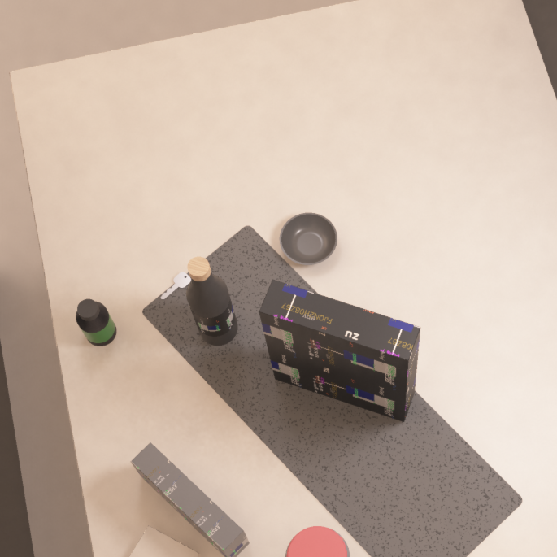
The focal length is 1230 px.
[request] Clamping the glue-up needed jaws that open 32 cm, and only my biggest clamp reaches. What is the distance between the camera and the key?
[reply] Maybe 193 cm.
